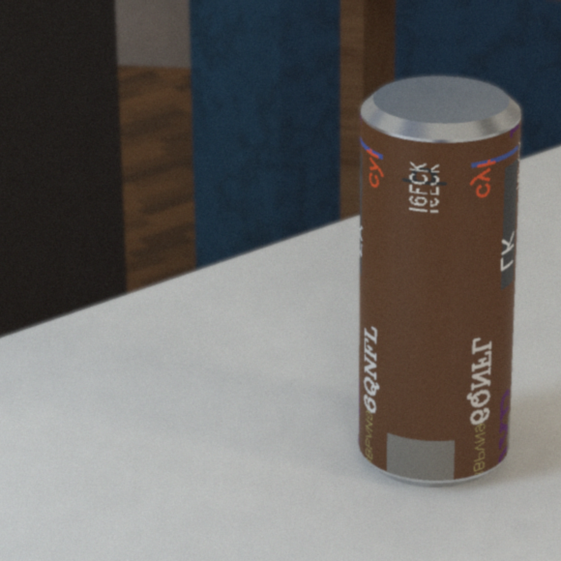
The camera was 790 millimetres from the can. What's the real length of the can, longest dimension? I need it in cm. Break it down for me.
Depth ~ 79.0 cm, as given
Edge pixels: (438, 487), (440, 76)
Size in pixels = sqrt((440 - 438)**2 + (487 - 76)**2) = 411 px
Focal length ~ 2340 px
Real size = depth * size in pixels / focal length = 79.0 * 411 / 2340 = 13.9 cm
